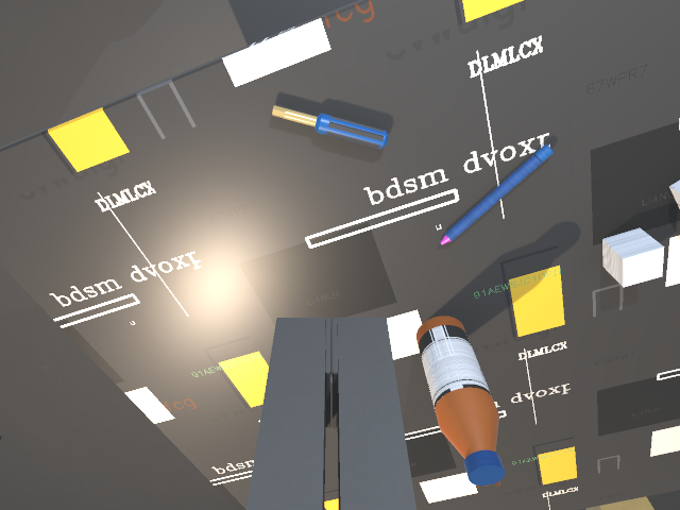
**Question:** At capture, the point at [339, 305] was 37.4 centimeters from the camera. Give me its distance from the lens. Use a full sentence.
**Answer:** The point at [339, 305] has a depth from the camera of 37.4 centimeters.

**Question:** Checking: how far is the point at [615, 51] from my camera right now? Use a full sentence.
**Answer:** The point at [615, 51] sits 26.9 centimeters from the camera.

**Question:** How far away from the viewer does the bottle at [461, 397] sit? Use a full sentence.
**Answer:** Seen from the camera, the bottle at [461, 397] lies at a depth of 31.1 centimeters.

